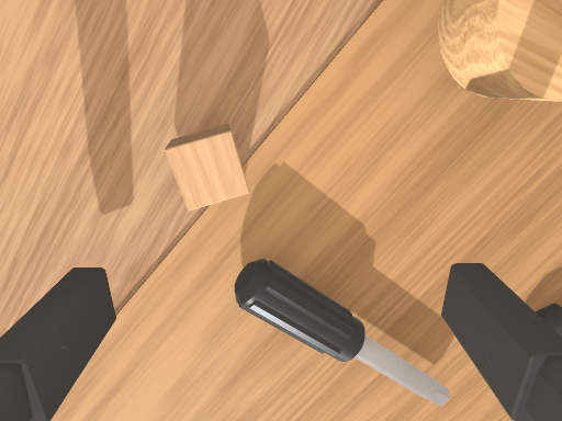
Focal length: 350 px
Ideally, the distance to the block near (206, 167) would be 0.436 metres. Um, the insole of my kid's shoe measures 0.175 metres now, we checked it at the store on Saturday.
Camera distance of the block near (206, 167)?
0.098 metres

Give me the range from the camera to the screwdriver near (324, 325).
0.126 metres

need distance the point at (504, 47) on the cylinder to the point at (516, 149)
0.057 metres

